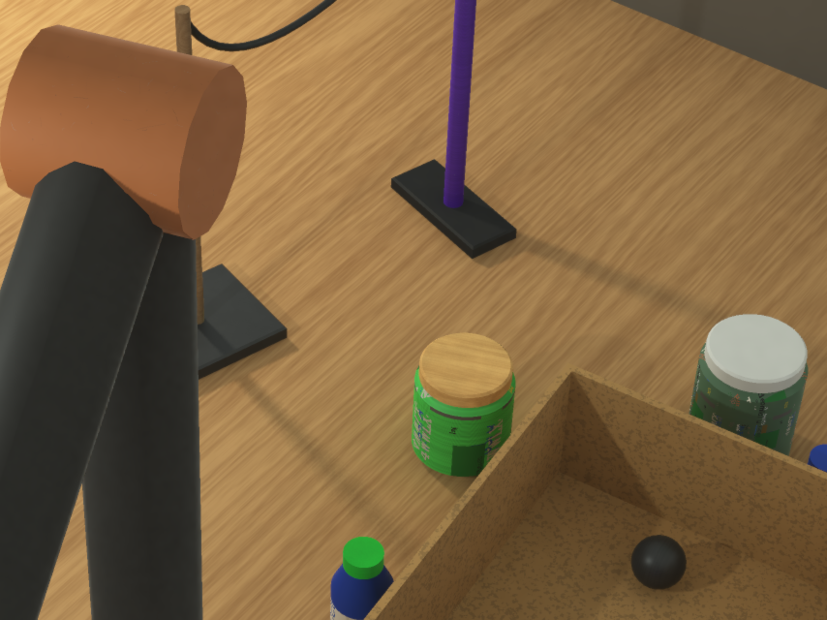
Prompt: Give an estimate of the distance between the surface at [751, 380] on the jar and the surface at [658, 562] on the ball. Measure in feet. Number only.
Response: 0.5

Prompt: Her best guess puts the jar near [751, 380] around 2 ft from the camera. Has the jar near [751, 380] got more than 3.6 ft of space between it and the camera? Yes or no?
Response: yes

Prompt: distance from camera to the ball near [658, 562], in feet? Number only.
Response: 5.4

